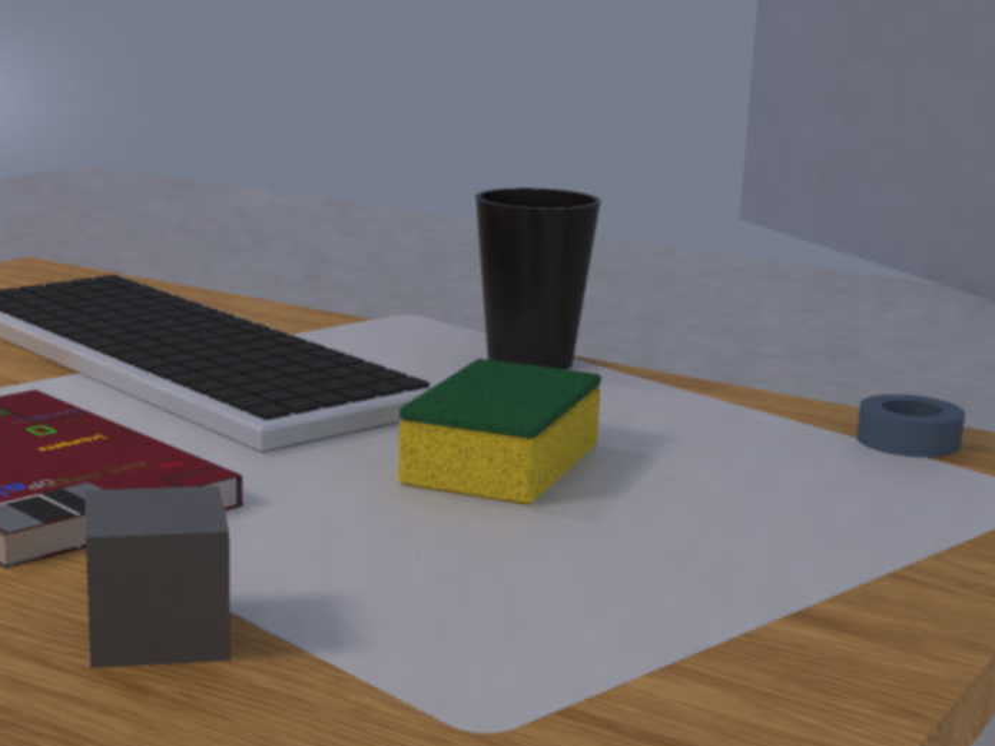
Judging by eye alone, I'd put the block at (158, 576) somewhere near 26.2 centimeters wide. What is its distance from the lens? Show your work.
Real span ≈ 5.0 cm
Edges: (88, 579), (228, 574)
Span in the image = sqrt((228 - 88)^2 + (579 - 574)^2) = 140 px
Focal length ≈ 1710 px
Depth = focal length * real span / span in the image = 1710 * 5.0 / 140 = 61.1 cm
